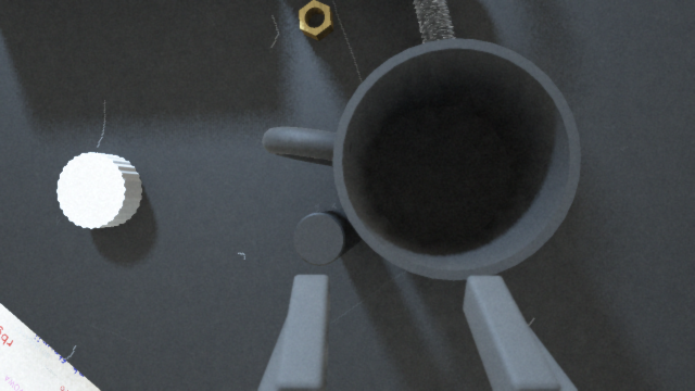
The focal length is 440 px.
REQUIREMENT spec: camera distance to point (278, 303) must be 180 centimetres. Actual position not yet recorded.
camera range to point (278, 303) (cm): 23.7
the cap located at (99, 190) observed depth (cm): 23.7
